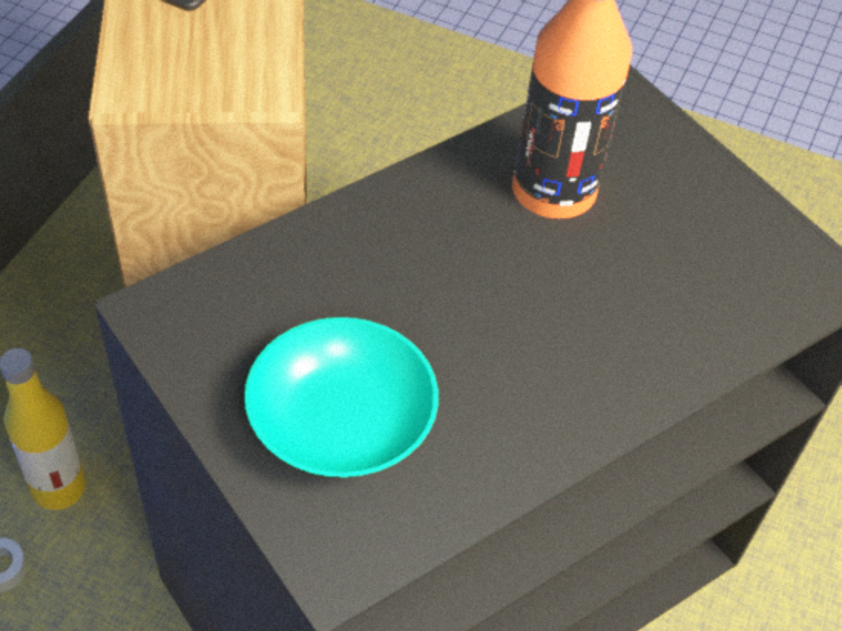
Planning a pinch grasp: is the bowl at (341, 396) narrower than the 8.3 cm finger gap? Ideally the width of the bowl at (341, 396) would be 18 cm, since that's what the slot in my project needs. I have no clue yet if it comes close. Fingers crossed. no
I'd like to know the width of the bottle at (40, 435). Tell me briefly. 5.8 cm or so.
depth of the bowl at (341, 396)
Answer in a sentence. It's 88.6 cm away.
